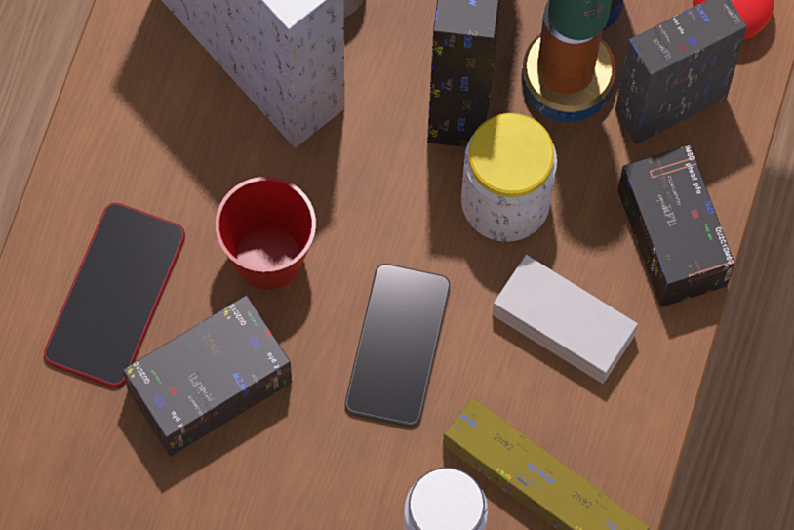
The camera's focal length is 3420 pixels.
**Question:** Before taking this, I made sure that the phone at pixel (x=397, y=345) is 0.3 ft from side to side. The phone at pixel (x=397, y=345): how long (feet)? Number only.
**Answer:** 0.6

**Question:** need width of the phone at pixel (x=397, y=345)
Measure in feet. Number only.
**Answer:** 0.3

